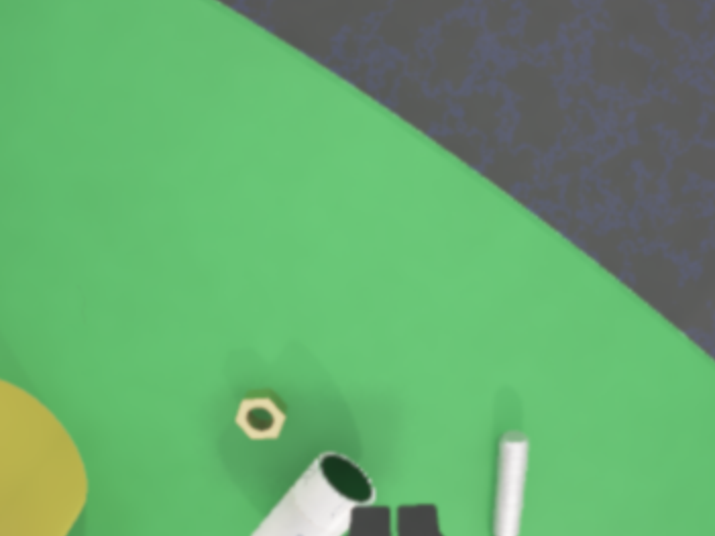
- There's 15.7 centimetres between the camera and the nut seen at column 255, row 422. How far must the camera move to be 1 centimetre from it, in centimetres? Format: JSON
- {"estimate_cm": 14.7}
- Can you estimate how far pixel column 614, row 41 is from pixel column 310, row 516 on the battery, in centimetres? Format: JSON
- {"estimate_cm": 62.1}
